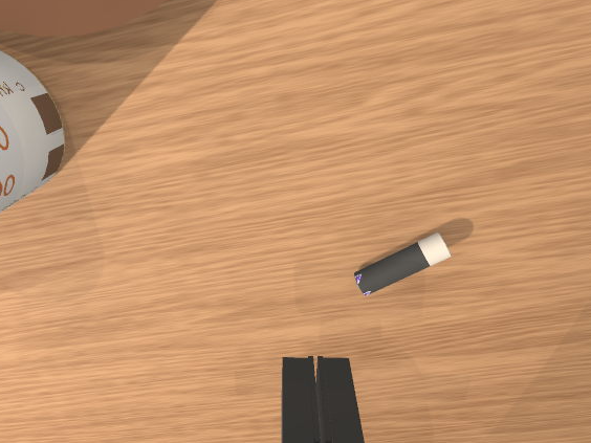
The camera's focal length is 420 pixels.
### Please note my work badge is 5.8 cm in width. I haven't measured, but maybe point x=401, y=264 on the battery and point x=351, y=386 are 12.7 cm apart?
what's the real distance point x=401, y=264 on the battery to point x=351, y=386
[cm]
12.9 cm

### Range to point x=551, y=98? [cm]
19.6 cm

